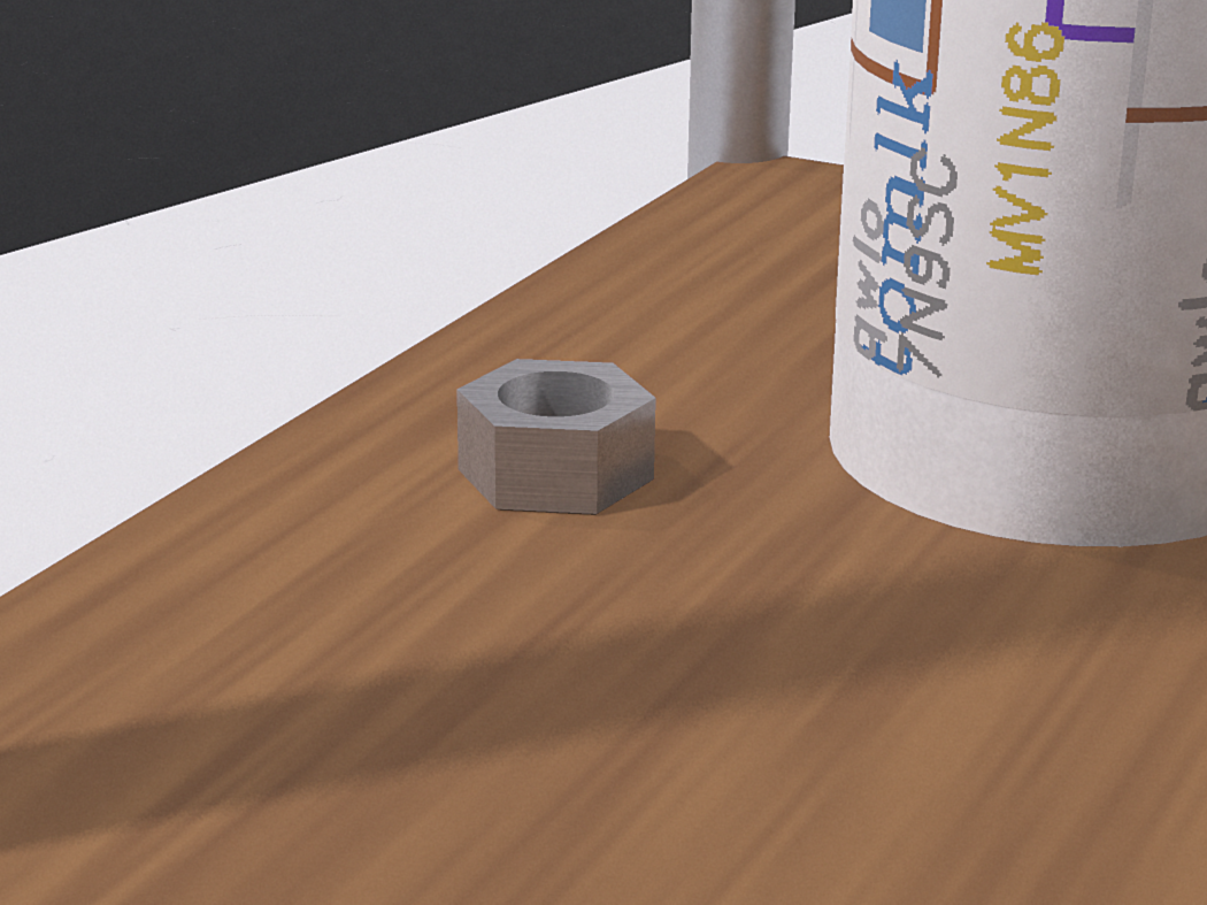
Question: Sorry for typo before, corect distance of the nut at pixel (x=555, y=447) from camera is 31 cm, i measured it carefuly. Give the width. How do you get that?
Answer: Depth = 31.0 cm (from the question)
Opposite edges: (458, 432), (654, 441)
Size in pixels = √((654 - 458)² + (441 - 432)²) = 196 px
Focal length ≈ 2310 px
True size = depth · size in pixels / focal length = 31.0 · 196 / 2310 = 2.6 cm
